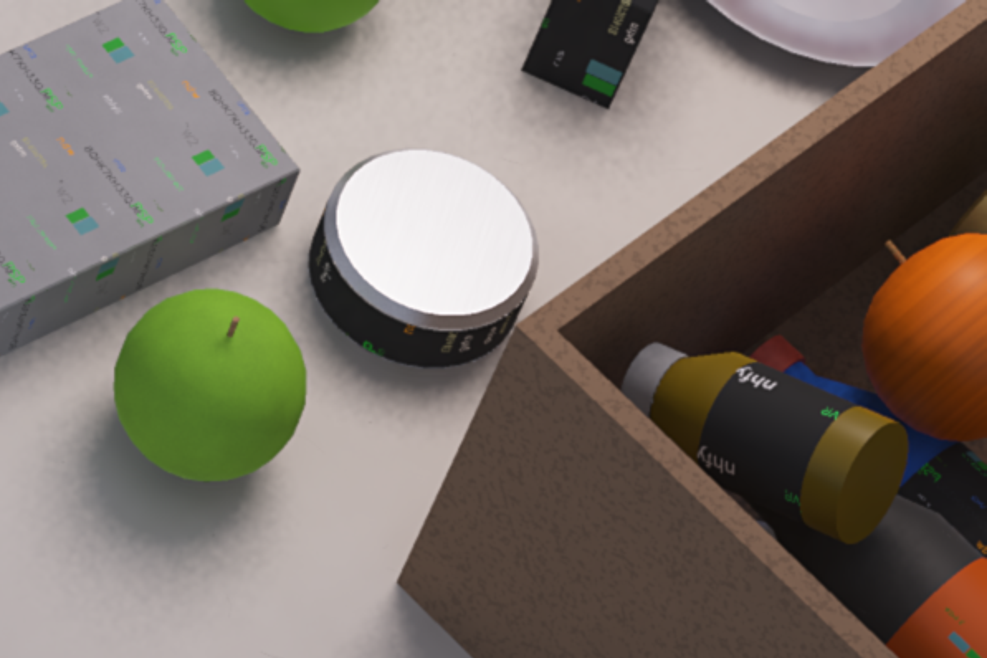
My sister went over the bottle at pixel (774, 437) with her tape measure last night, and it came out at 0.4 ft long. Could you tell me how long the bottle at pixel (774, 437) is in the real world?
0.4 ft
